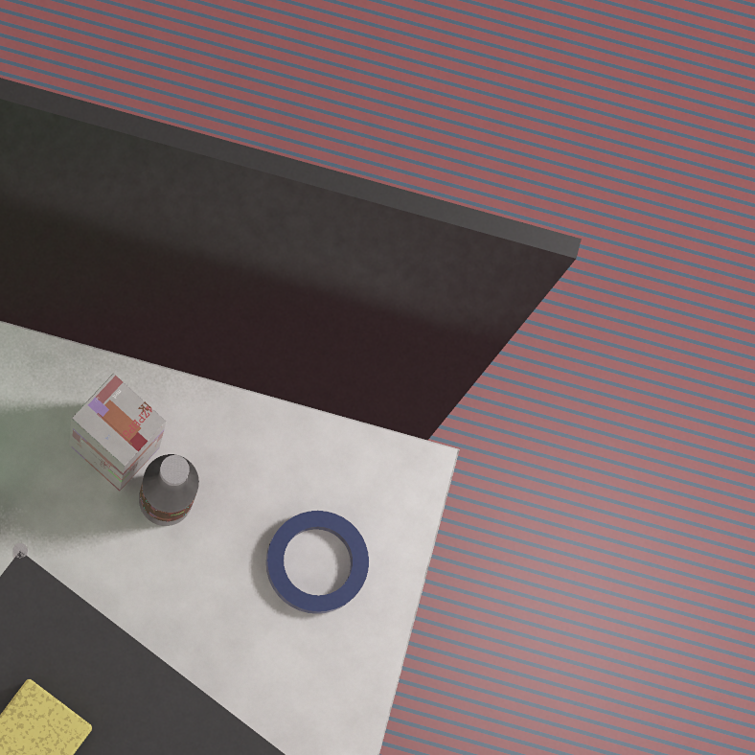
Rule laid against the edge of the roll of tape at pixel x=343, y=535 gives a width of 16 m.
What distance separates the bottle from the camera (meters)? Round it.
Around 3.2 m
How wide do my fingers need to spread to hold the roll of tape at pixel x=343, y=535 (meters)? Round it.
I think there's been a mix-up: it looks like 0.1 m, not 16 m.
